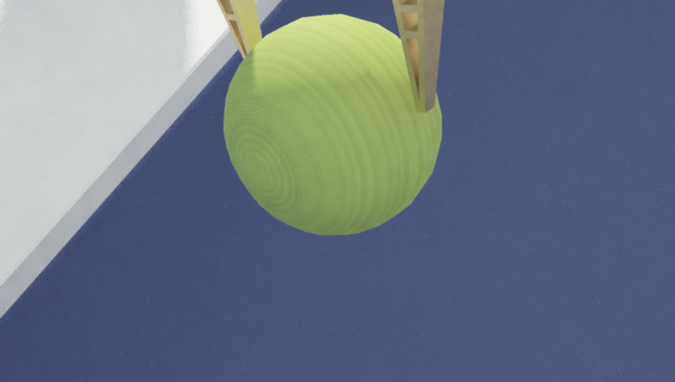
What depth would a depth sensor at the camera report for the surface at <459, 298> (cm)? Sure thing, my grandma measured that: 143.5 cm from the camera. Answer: 143.5 cm
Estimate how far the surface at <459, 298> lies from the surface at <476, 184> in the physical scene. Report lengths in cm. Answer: 23.4 cm
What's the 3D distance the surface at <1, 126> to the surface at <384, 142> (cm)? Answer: 47.1 cm
